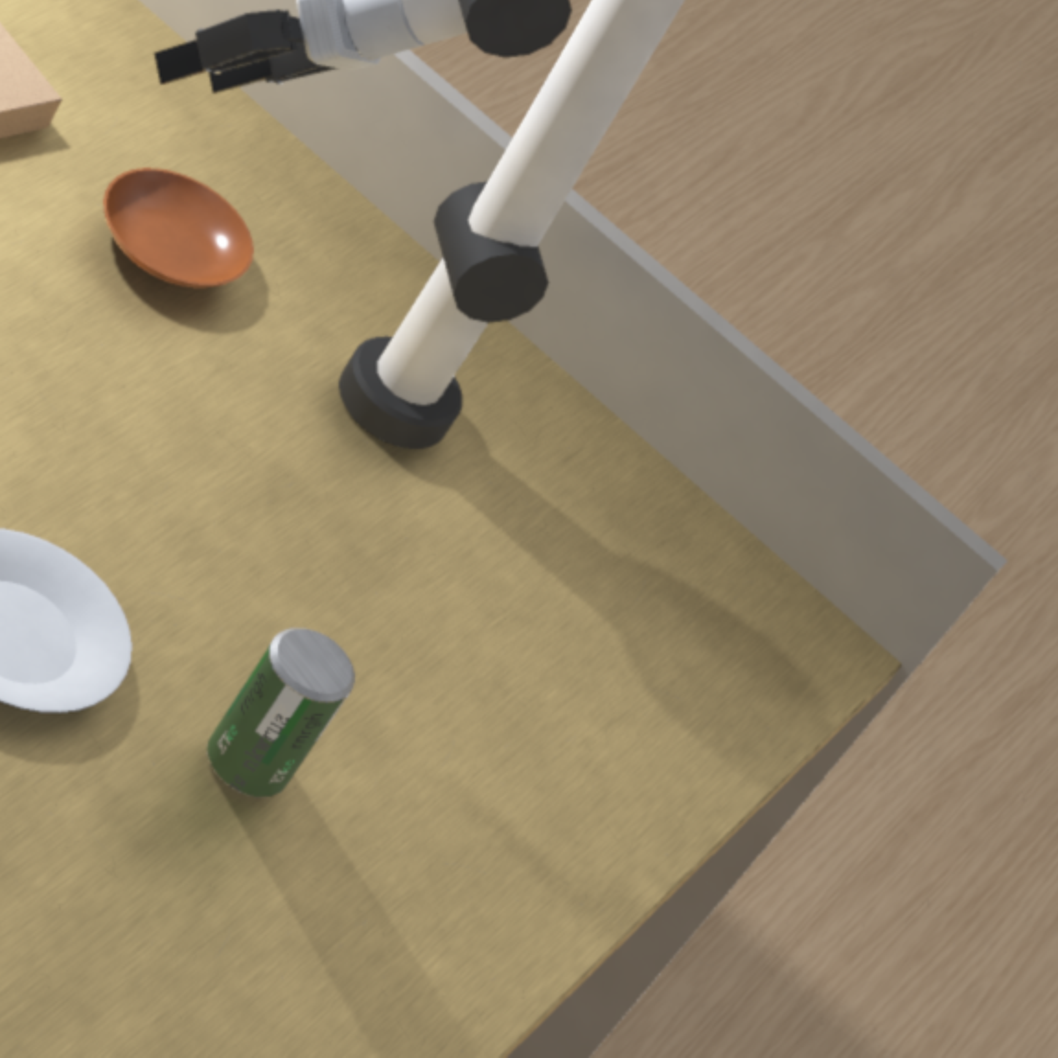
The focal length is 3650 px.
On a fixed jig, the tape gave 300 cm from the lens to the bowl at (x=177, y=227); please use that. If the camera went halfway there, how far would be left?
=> 150 cm
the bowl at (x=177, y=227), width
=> 13 cm
